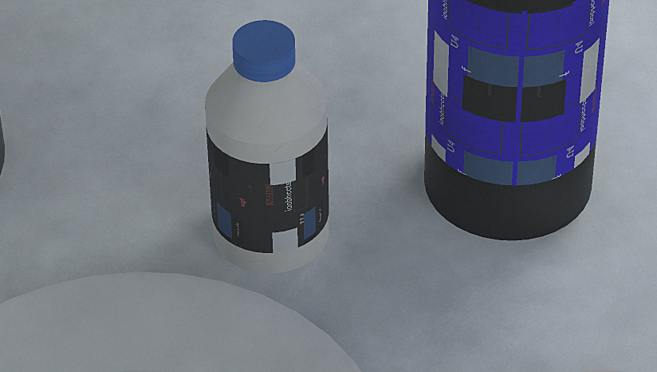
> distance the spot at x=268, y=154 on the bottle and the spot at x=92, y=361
13.2 cm
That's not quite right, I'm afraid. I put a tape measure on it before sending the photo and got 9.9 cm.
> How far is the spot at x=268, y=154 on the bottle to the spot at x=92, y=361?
9.9 cm
